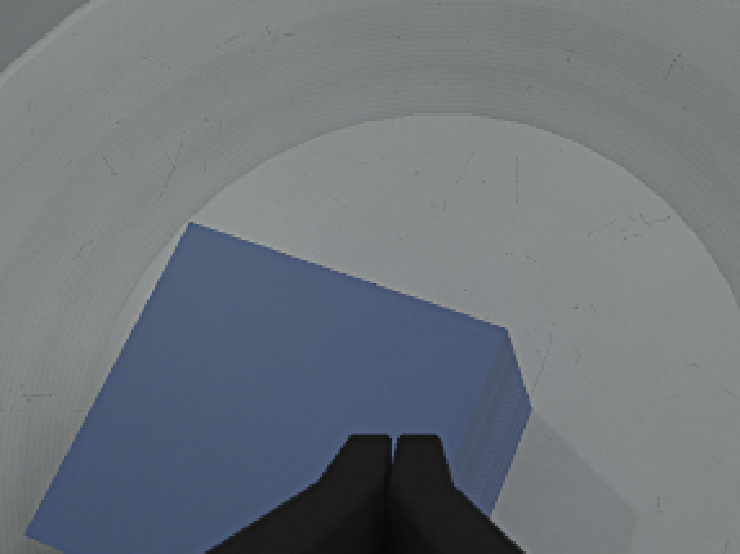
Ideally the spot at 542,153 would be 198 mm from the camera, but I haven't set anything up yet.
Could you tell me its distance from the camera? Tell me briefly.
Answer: Around 258 mm.
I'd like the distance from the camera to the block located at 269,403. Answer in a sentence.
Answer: It's 200 mm away.
